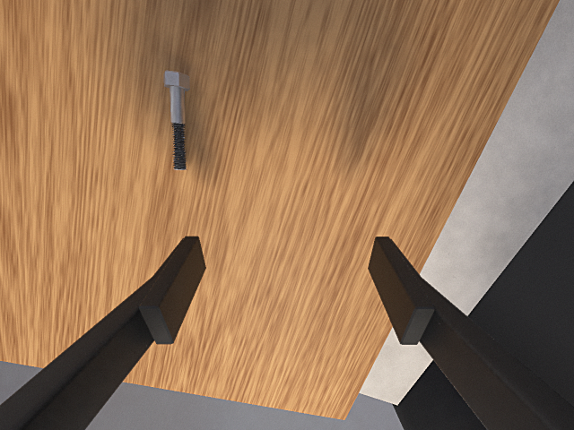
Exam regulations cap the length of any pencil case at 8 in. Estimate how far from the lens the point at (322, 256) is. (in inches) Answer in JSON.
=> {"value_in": 6.8}
